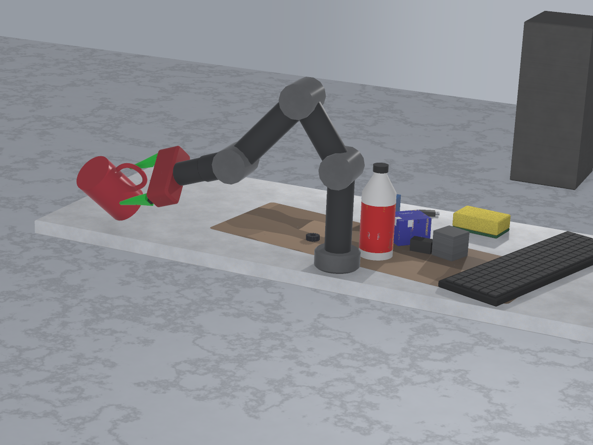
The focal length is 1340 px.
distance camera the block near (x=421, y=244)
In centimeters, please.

263 centimeters

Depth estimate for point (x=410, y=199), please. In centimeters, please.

547 centimeters

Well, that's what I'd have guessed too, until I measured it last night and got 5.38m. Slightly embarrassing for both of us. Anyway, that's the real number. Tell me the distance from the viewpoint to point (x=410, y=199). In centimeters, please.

538 centimeters

